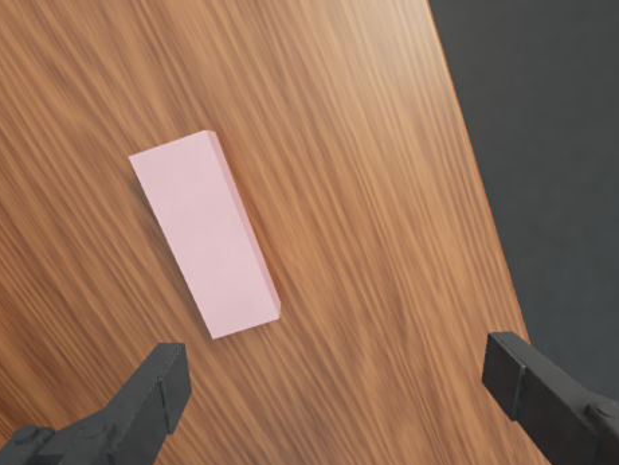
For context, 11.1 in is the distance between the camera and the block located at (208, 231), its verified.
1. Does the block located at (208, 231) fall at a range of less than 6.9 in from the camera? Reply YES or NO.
NO
